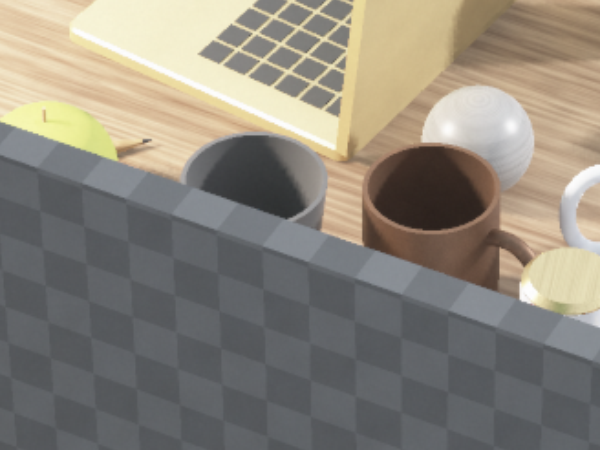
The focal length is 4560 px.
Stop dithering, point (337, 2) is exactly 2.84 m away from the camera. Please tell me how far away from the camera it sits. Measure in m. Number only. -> 2.84
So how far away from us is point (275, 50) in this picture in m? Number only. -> 2.81
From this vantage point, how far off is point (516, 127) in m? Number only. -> 2.68
